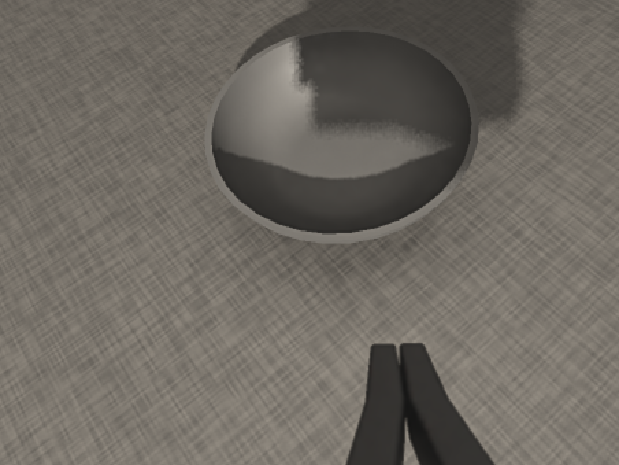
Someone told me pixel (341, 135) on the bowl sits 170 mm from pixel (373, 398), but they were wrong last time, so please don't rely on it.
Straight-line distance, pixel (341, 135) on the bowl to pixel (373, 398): 181 mm.
